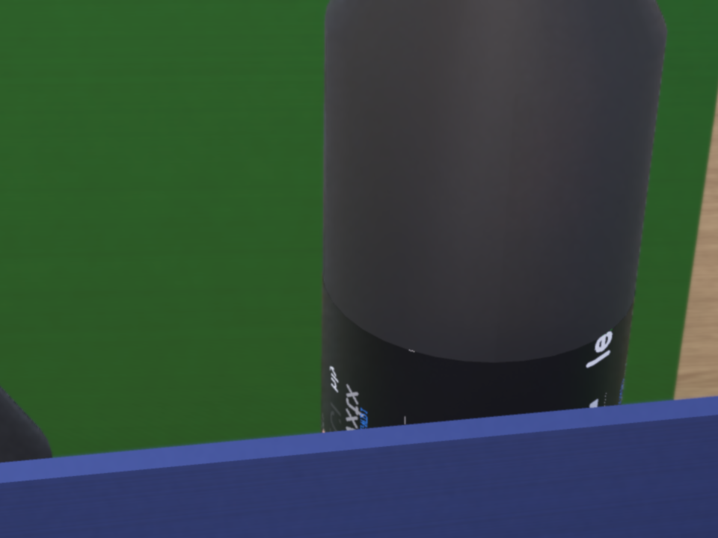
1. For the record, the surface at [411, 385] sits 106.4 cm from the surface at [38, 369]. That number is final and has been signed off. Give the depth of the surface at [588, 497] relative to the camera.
32.9 cm from the camera.
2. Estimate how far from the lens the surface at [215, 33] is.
124.7 cm.
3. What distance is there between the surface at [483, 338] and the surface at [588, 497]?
Straight line: 4.4 cm.
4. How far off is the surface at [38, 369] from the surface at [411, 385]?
It comes to 106.4 cm.
